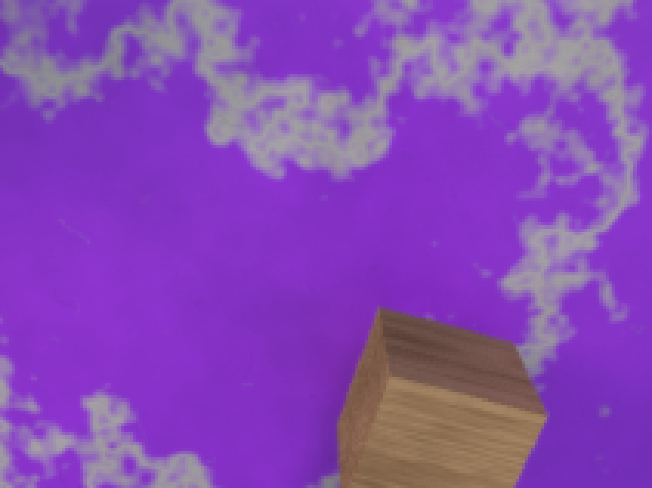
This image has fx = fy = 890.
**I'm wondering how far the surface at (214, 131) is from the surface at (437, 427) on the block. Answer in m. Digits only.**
0.087

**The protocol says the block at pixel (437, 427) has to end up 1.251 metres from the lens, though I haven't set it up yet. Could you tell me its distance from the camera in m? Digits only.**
0.2

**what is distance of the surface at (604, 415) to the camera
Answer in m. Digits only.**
0.243

